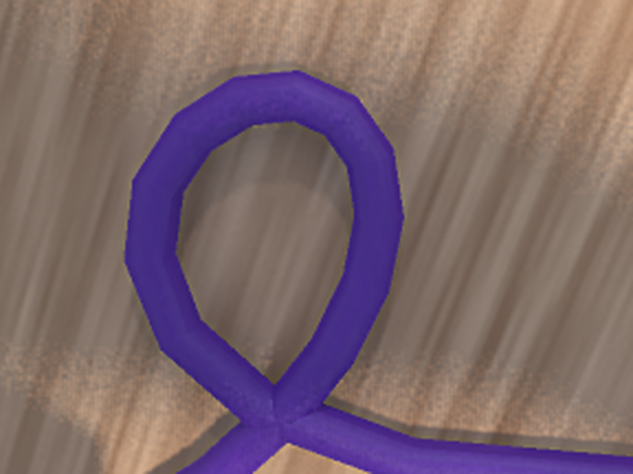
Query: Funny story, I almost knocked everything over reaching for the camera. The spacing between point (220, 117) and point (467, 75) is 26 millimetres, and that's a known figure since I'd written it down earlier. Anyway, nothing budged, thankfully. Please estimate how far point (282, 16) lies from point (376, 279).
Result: A string stretched from point (282, 16) to point (376, 279) would measure 30 millimetres.
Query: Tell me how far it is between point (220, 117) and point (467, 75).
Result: Taking depth into account, point (220, 117) and point (467, 75) are 26 millimetres apart.
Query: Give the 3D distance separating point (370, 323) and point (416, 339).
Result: From point (370, 323) to point (416, 339) it is 7 millimetres.
